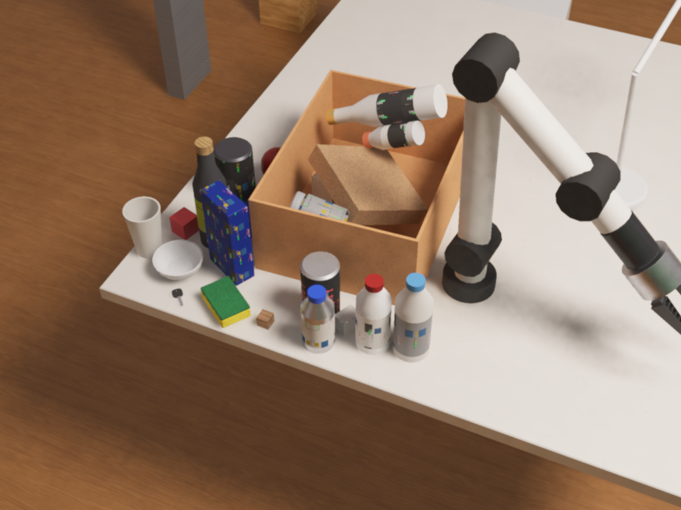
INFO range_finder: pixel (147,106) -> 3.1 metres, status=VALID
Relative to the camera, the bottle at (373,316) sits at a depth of 1.6 metres.
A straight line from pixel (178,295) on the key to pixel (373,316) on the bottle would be 0.4 metres long.
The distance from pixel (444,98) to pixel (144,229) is 0.6 metres.
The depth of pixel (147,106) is 3.1 metres.
